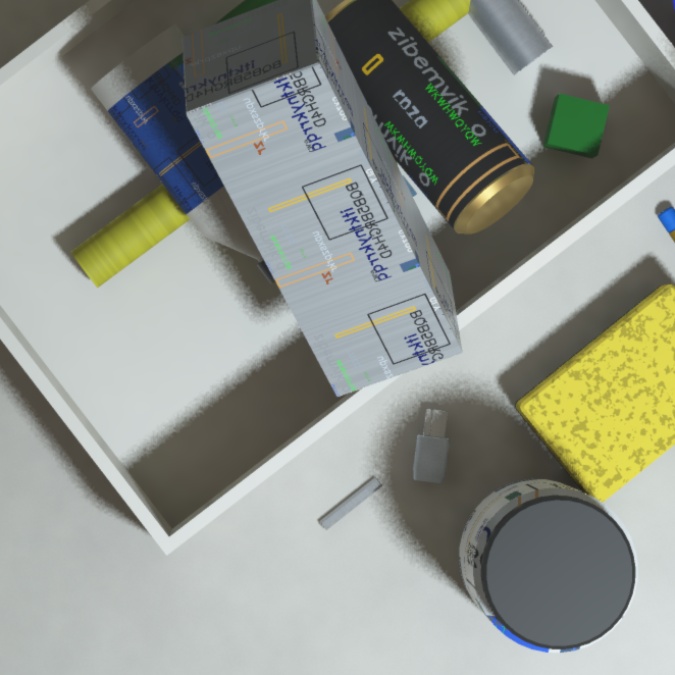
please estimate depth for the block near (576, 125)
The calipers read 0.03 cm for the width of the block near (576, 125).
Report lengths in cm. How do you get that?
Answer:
0.03 cm can't be right, so I'll go by the picture.
Real span ~ 3.0 cm
Opposite edges: (550, 119), (602, 132)
Span in the image = sqrt((602 - 550)**2 + (132 - 119)**2) = 54 px
Focal length ~ 3110 px
Distance = focal length * real span / span in the image = 3110 * 3.0 / 54 = 172.8 cm
